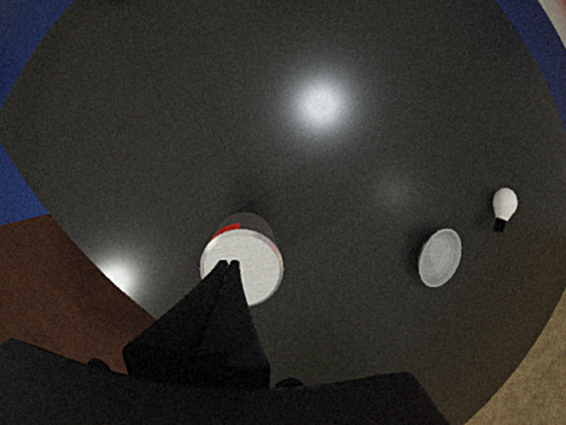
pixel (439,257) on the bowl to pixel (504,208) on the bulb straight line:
6.4 in.
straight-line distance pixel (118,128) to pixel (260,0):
10.8 in.
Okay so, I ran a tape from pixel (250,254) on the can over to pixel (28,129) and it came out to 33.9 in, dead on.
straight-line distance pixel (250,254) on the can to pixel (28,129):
33.9 in.
